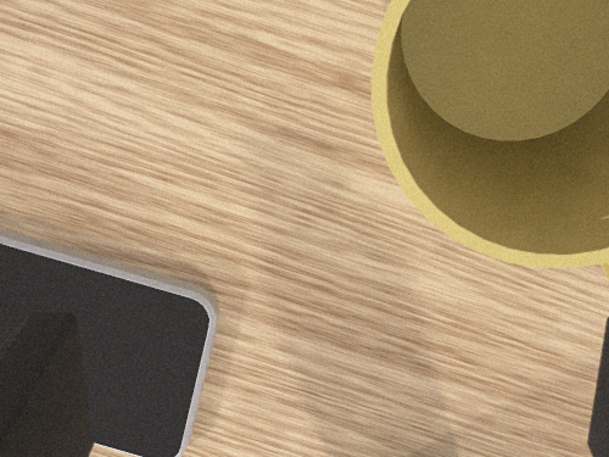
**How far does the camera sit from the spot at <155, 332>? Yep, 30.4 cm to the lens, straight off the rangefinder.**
30.4 cm

